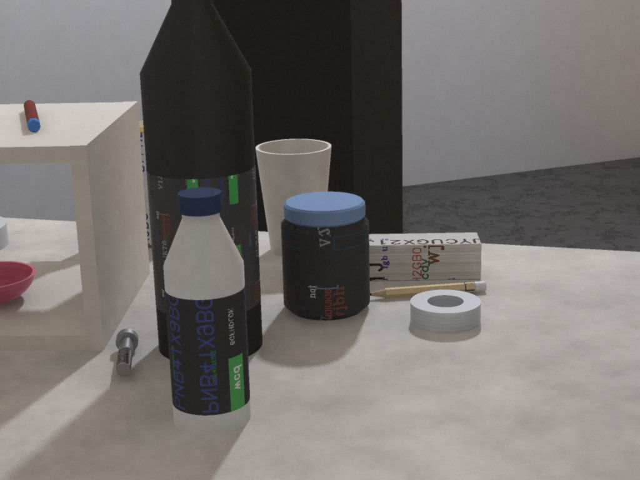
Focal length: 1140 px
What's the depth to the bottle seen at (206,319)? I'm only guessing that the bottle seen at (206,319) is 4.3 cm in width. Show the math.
Real span ≈ 5.5 cm
Opposite edges: (166, 313), (246, 308)
Span in the image = √((246 - 166)² + (313 - 308)²) = 80 px
Distance from the camera = focal length · real span / span in the image = 1140 · 5.5 / 80 = 78.4 cm
